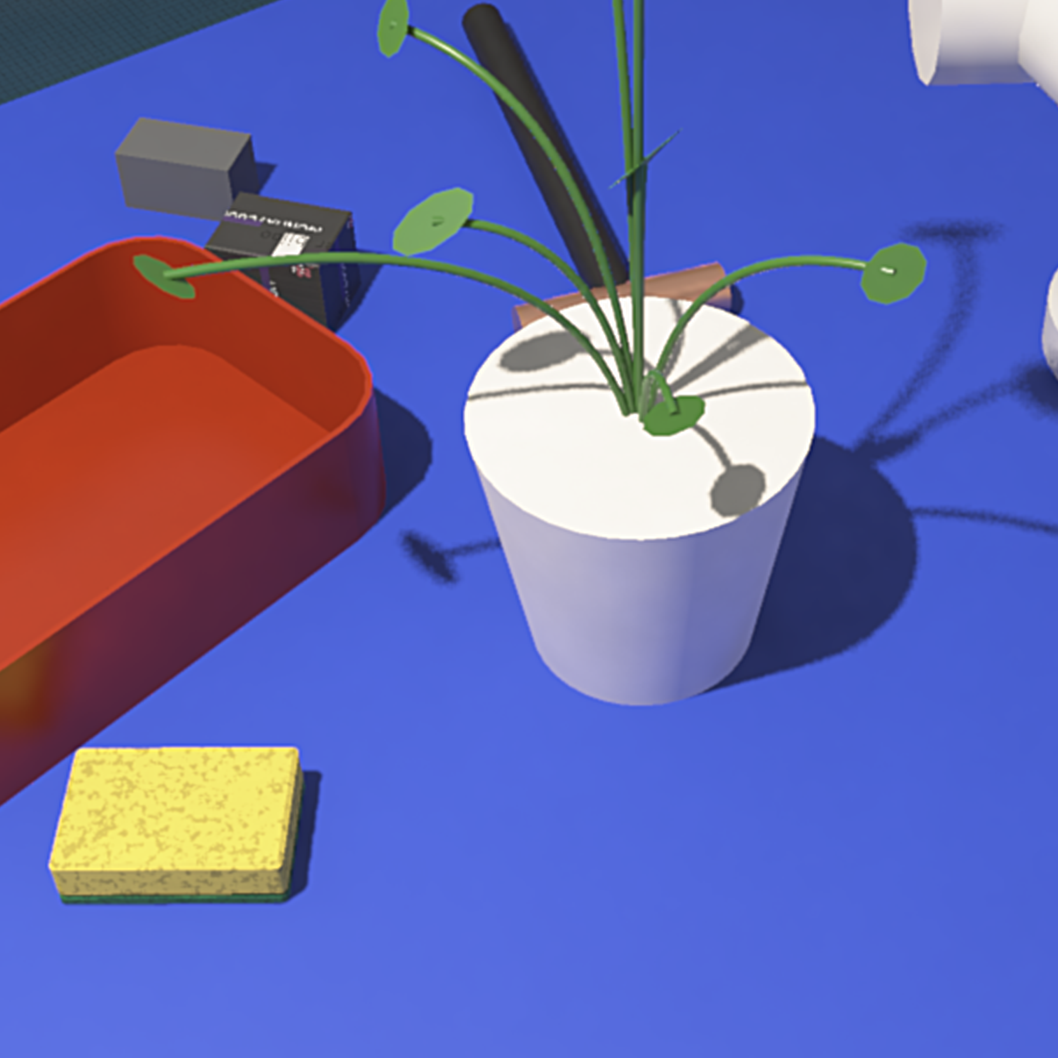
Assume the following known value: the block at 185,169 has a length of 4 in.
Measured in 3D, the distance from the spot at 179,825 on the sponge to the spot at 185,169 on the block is 23 in.
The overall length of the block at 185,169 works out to 4 in.
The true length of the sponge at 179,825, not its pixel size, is 5 in.
